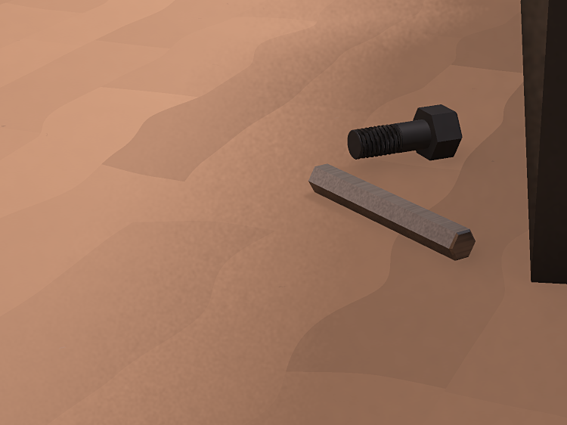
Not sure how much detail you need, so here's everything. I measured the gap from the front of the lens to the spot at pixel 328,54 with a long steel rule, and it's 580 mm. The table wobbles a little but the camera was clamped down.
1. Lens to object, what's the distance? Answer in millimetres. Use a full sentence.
Measured from the camera, the spot at pixel 328,54 is 580 mm away.
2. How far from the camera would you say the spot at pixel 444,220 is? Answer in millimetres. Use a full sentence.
Measured from the camera, the spot at pixel 444,220 is 397 mm away.
